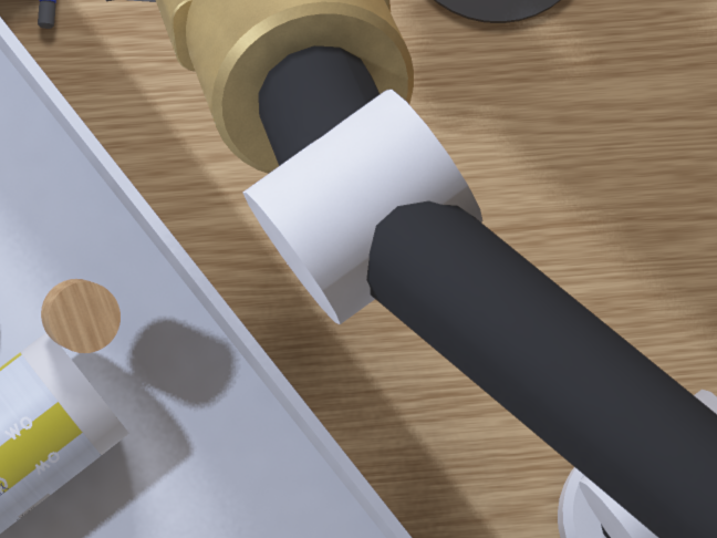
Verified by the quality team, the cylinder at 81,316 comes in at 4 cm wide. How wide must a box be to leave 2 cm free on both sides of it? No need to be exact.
8 cm
